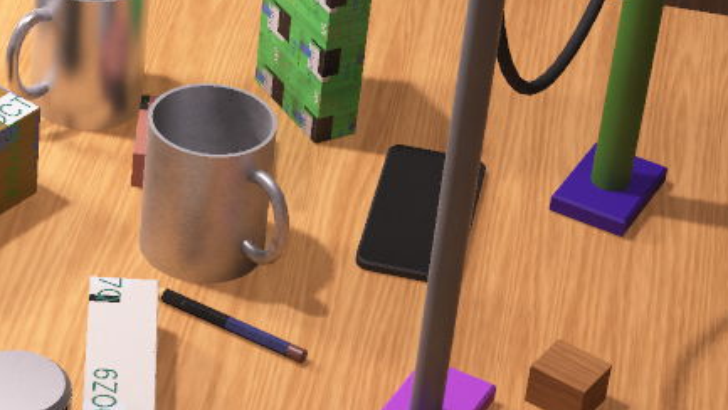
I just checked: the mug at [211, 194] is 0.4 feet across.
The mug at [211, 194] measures 0.4 feet across.
